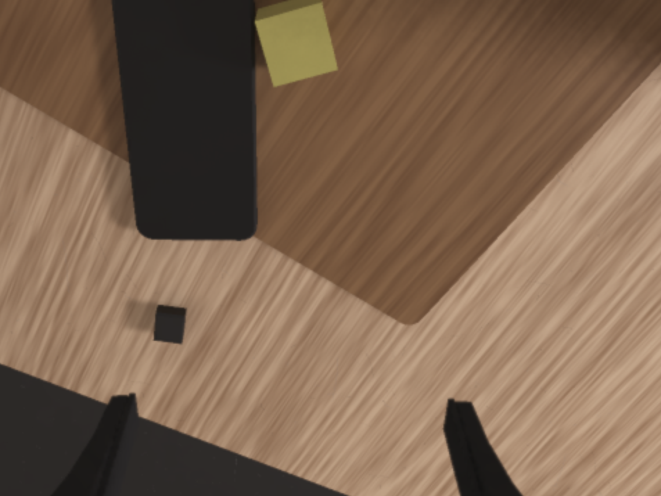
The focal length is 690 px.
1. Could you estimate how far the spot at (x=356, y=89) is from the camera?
Around 0.4 m
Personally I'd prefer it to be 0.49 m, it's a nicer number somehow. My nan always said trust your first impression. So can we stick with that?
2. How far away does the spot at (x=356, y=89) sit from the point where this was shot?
Around 0.4 m
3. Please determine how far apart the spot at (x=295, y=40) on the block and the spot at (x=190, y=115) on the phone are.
Around 0.08 m
